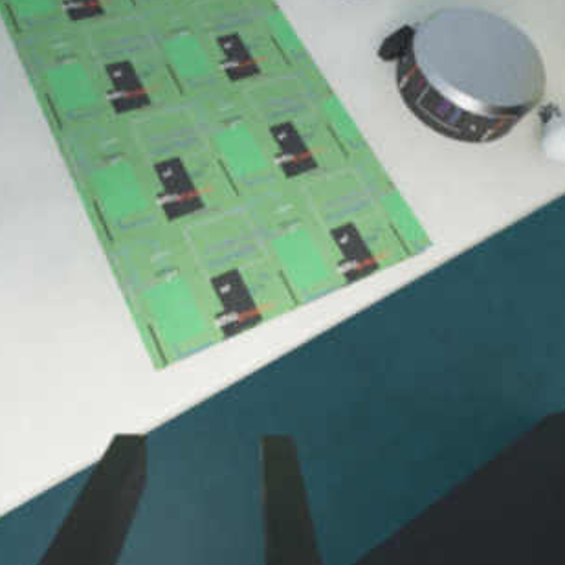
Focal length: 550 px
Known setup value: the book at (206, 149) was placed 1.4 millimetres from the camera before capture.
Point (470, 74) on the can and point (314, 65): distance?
91 millimetres
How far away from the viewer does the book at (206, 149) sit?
That 1.4 millimetres doesn't fit this picture. I'd estimate 293 millimetres.
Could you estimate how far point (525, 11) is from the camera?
411 millimetres
